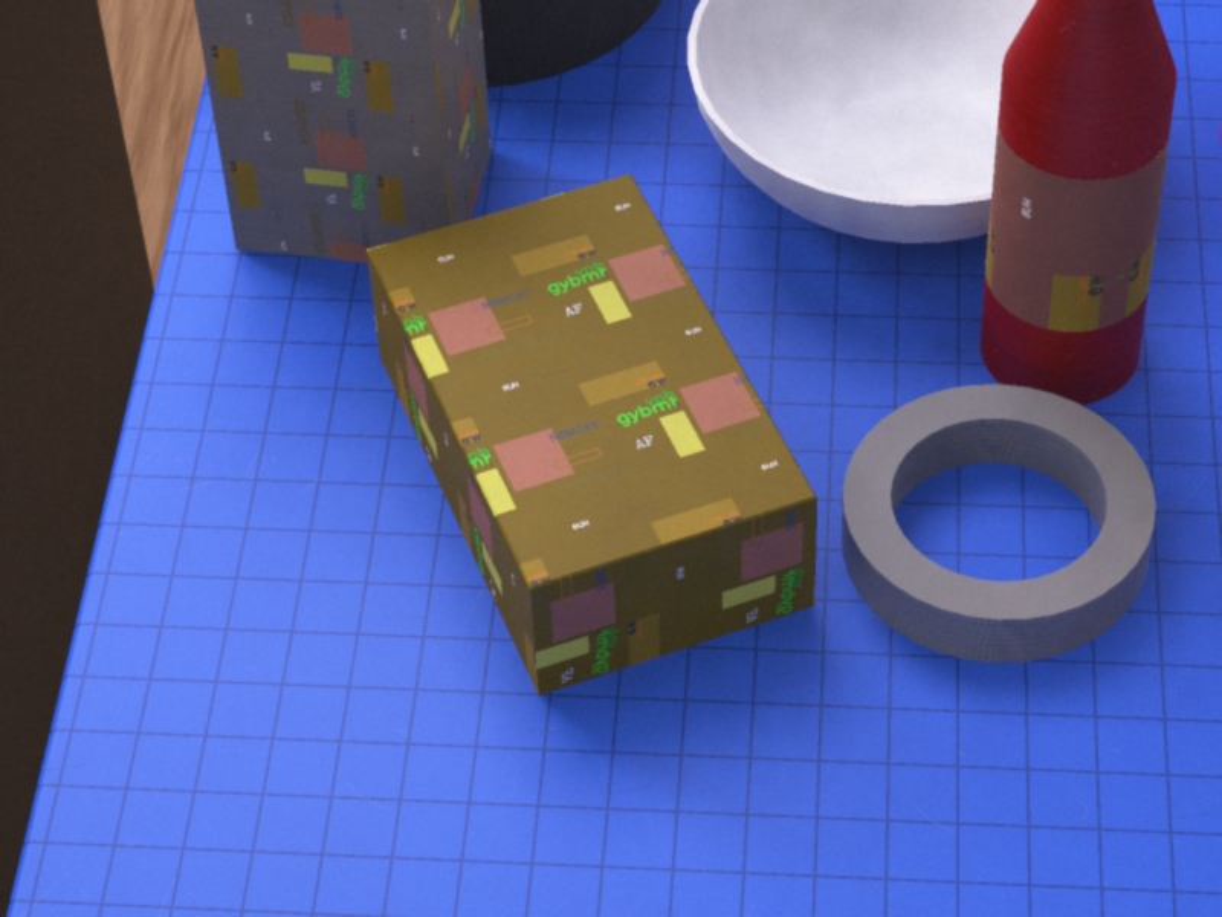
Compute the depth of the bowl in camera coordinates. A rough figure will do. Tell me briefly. 128 cm or so.
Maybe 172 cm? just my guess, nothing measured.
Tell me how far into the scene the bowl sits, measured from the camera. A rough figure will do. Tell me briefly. Roughly 128 cm from the viewpoint.
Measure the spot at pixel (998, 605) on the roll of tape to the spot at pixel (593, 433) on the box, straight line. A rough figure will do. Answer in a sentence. It comes to 15 cm.
